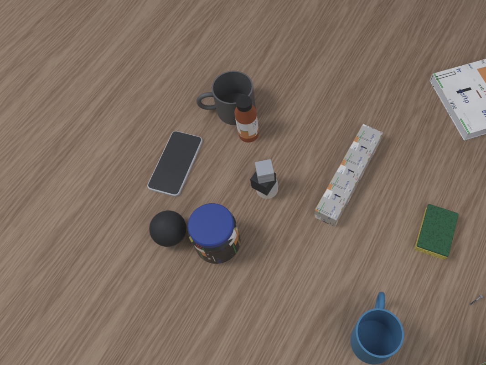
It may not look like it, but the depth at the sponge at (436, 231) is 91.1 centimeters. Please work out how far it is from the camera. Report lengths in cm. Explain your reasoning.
Distance from the camera: about 91.1 cm (as stated)
So the depth is 91.1 cm.
